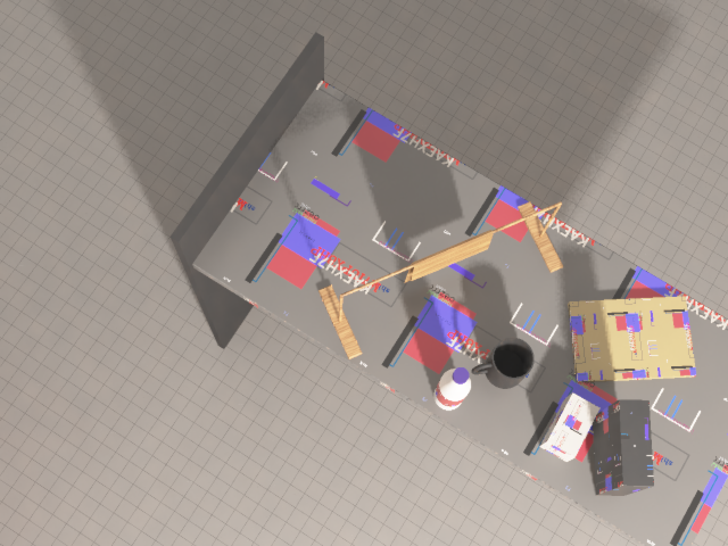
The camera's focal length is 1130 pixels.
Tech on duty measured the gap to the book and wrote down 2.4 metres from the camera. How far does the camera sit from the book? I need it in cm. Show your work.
Distance: about 240.0 cm (from the question)
There's nothing to calculate: the depth is 240.0 cm.
